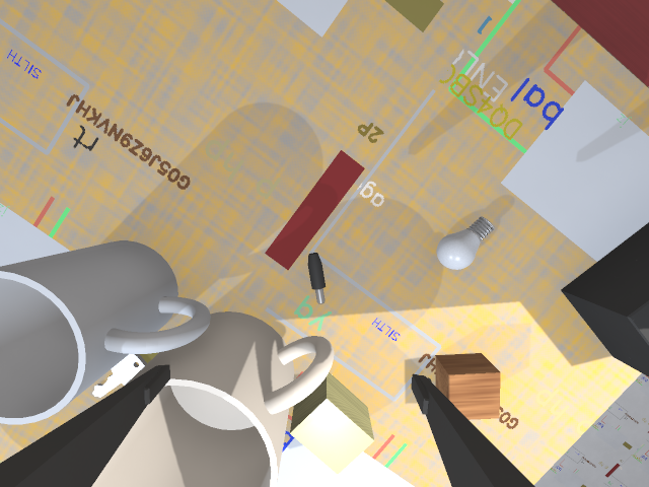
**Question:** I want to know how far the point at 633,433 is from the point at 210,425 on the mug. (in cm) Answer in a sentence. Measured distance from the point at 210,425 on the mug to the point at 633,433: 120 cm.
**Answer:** As the crow flies, the point at 210,425 on the mug to the point at 633,433 is 120 cm.

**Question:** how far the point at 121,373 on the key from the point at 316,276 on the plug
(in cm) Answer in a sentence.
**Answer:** Between the point at 121,373 on the key and the point at 316,276 on the plug, the distance is 12.3 cm.

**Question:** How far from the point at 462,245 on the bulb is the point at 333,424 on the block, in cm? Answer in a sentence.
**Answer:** As the crow flies, the point at 333,424 on the block to the point at 462,245 on the bulb is 10.8 cm.

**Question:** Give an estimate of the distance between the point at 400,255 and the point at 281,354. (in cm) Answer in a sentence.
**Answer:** Going straight from the point at 400,255 to the point at 281,354 covers 8 cm.

